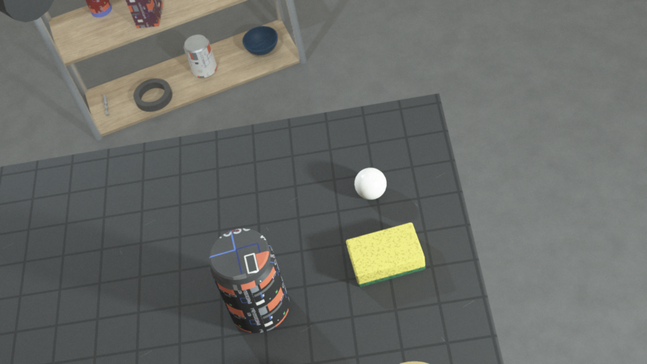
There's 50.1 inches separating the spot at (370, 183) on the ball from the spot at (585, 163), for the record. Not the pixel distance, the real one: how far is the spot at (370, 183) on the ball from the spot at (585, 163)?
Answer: 50.1 inches
